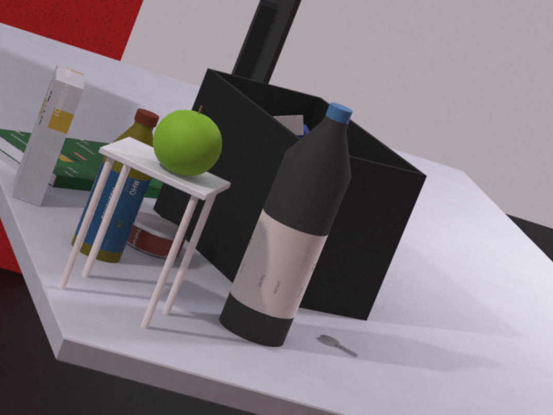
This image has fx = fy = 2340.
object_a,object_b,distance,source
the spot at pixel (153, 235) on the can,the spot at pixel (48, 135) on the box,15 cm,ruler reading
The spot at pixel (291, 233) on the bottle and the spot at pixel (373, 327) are 27 cm apart.
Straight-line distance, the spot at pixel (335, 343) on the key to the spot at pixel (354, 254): 13 cm.
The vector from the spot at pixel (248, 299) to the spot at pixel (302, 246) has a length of 8 cm.
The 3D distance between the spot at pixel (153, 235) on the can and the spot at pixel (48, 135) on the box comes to 15 cm.
